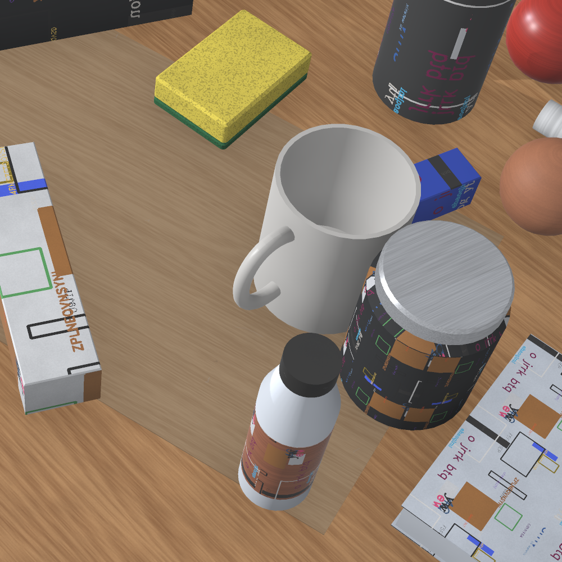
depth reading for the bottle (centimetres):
62.1
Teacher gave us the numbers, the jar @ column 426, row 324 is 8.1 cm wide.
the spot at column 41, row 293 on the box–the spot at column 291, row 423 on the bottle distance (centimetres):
18.8
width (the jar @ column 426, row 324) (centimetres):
8.1
